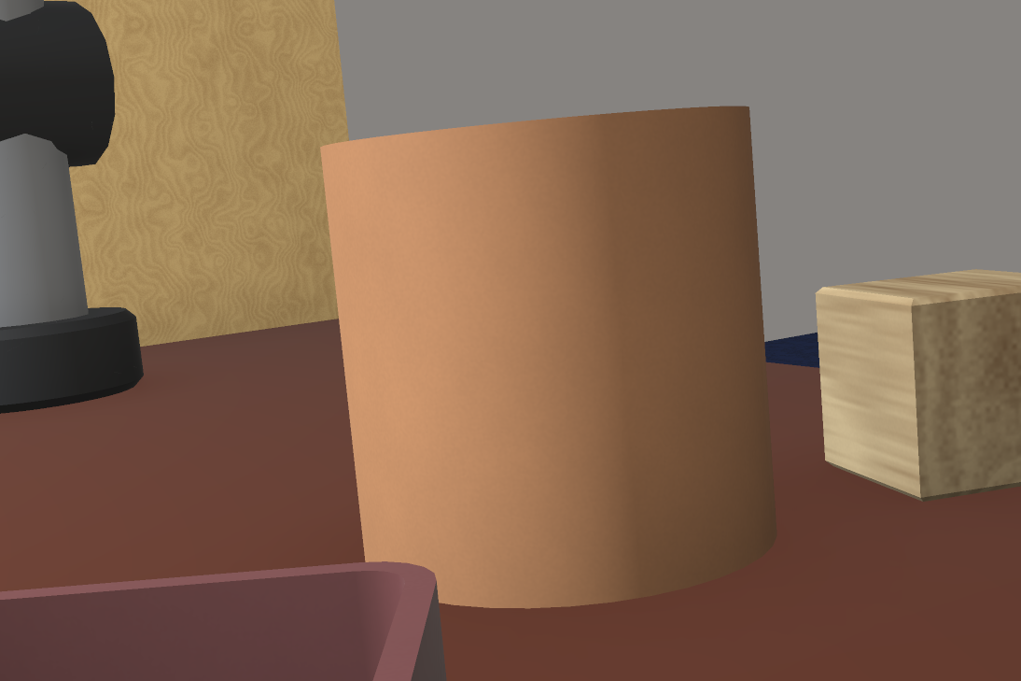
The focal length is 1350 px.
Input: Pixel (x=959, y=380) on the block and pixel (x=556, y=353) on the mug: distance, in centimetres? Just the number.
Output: 10.5
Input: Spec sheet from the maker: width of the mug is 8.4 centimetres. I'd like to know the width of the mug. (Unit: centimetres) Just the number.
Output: 8.4
